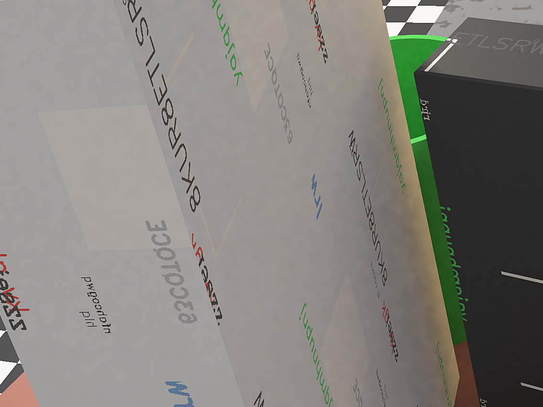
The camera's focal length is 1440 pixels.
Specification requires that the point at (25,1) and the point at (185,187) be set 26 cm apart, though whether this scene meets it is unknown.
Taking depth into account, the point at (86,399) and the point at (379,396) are 14 cm apart.
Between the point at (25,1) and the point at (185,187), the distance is 6 cm.
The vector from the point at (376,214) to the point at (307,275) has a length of 8 cm.
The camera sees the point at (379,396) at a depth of 48 cm.
